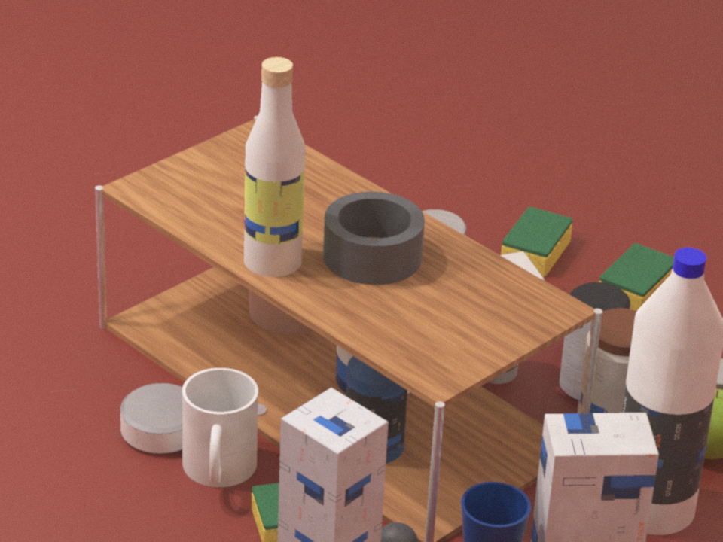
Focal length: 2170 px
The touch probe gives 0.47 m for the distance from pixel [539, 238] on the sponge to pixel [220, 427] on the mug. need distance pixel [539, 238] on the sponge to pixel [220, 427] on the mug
0.47 m.
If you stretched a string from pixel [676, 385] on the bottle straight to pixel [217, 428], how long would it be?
0.38 m.
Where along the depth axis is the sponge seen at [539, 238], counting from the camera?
2.14 m.
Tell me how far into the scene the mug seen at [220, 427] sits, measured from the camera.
1.81 m.
